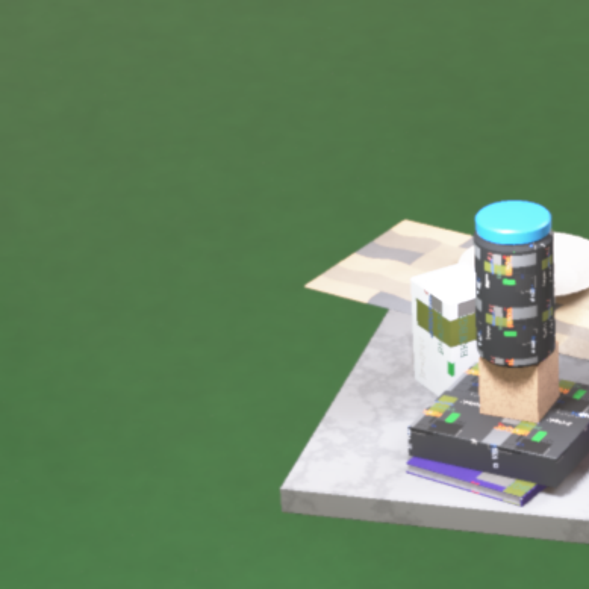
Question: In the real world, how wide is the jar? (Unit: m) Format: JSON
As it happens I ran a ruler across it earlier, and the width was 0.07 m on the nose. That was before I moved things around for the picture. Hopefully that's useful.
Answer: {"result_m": 0.07}

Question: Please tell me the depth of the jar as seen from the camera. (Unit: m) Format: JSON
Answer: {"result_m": 2.46}

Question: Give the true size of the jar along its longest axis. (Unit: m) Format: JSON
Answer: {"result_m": 0.15}

